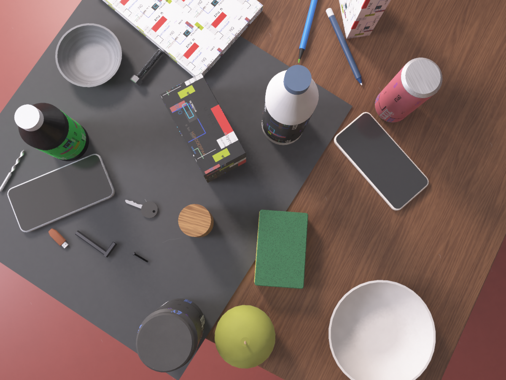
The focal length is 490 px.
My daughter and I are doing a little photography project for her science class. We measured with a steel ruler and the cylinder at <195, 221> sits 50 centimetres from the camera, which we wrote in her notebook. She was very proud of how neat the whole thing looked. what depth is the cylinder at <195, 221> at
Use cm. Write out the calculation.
Distance ~ 50.0 cm (given)
There's nothing to calculate: the depth is 50.0 cm.
